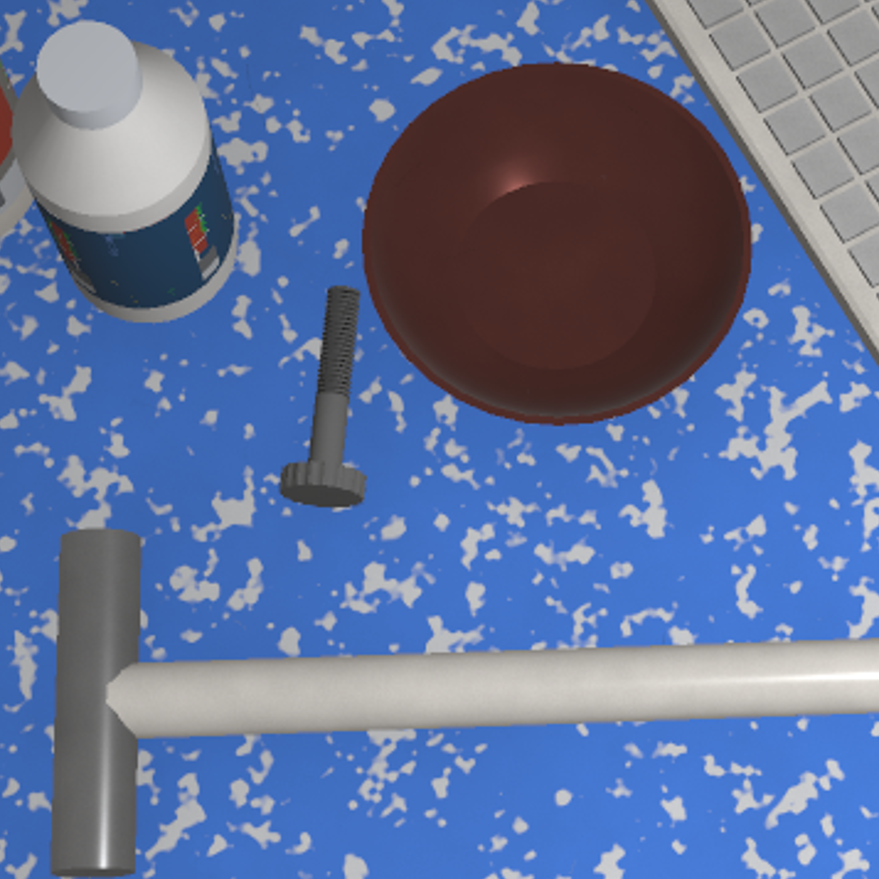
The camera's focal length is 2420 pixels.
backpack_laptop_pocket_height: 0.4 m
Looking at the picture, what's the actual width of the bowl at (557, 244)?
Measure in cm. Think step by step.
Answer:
Depth ≈ 82.4 cm
Opposite edges: (424, 375), (689, 110)
Size in the image = √((689 − 424)² + (375 − 110)²) = 375 px
Physical size = depth × size in the image / focal length = 82.4 × 375 / 2420 = 12.8 cm
